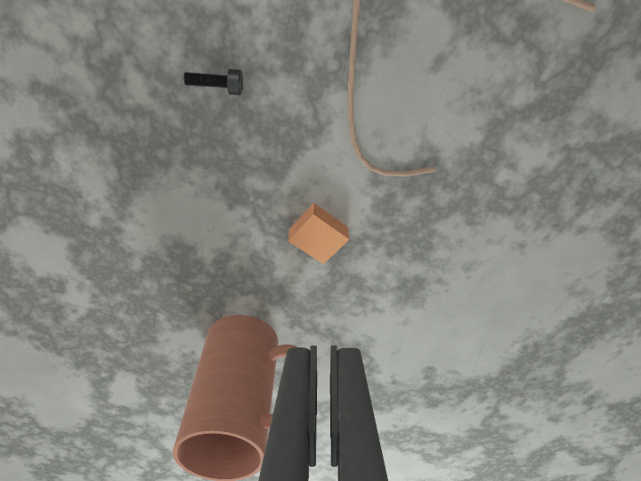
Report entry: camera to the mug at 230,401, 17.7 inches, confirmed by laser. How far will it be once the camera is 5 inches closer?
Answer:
12.7 inches
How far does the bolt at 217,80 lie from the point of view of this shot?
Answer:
about 14.8 inches
